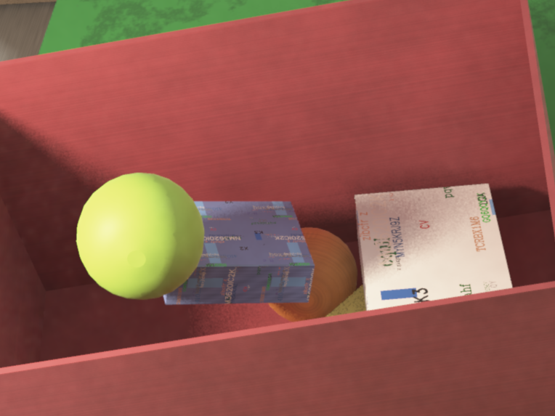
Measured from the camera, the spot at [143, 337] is 1.4m away.
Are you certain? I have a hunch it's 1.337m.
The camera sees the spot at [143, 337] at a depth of 1.4m.
